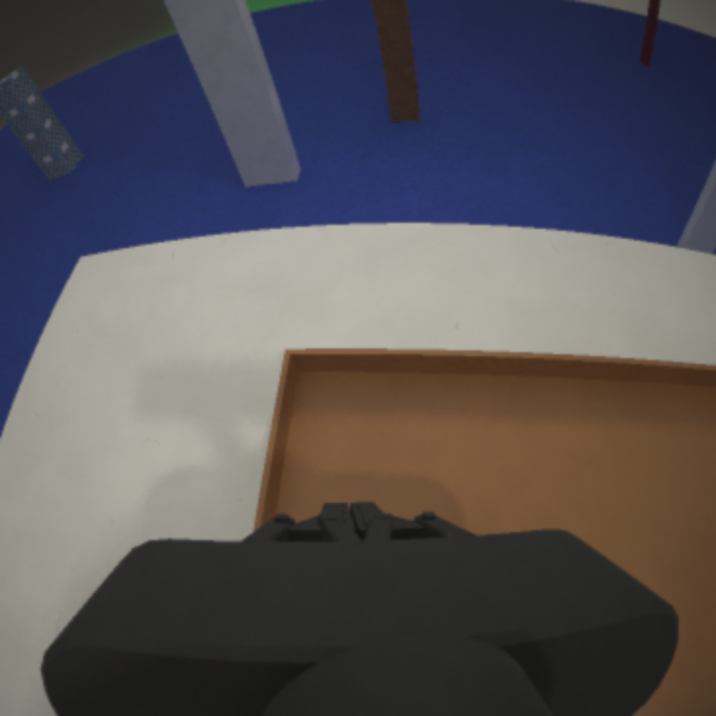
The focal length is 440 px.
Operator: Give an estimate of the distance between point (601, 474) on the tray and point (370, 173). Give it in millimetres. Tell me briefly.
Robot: ~1496 mm
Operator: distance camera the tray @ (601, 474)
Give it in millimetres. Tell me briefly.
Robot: Maybe 196 mm.
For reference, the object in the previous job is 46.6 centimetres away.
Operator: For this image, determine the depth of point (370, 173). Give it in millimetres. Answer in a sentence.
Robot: The depth is 1507 mm.
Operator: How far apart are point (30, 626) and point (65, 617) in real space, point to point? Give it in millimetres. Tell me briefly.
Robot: approx 34 mm
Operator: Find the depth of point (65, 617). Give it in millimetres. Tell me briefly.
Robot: 186 mm from the camera.
